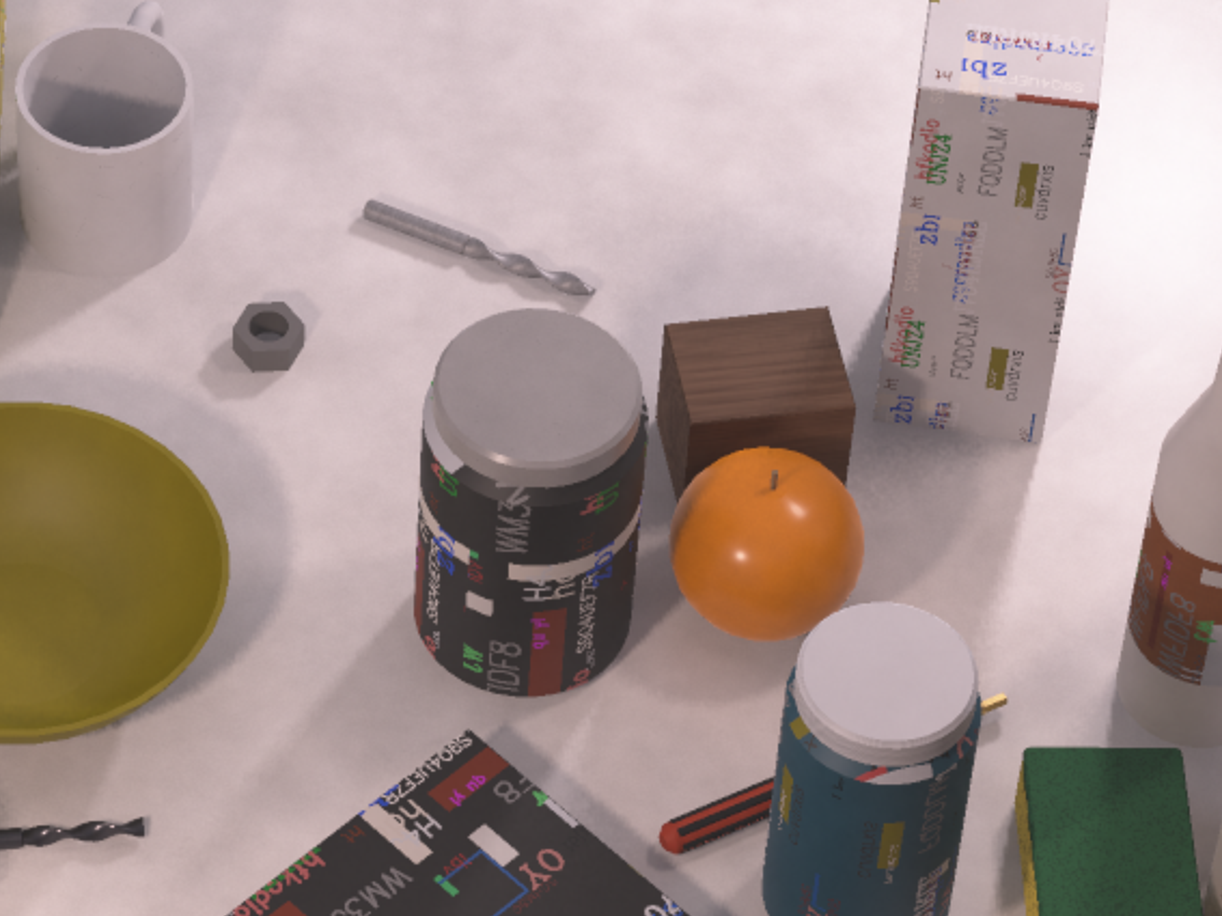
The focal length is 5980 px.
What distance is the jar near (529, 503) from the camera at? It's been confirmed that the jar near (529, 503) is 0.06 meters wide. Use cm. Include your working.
True size ≈ 6.0 cm (given)
Opposite edges: (420, 495), (641, 509)
Apparent size = √((641 - 420)² + (509 - 495)²) = 221 px
Distance = focal length × true size / apparent size = 5980 × 6.0 / 221 = 162.4 cm
